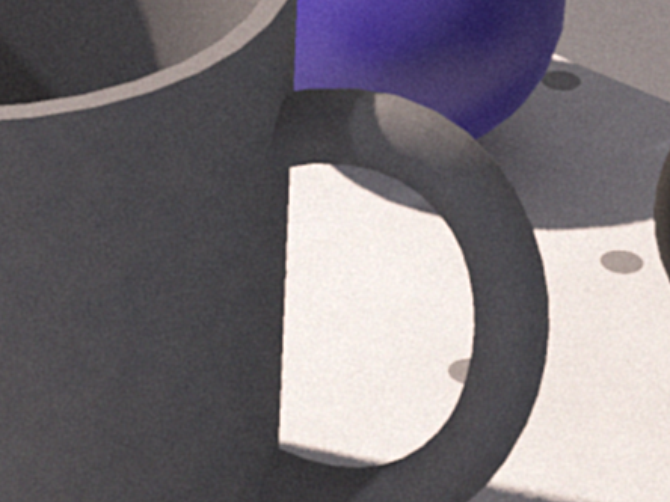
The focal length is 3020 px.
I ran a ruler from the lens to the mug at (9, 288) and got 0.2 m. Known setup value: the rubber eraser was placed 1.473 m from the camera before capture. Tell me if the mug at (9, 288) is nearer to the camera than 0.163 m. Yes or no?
No
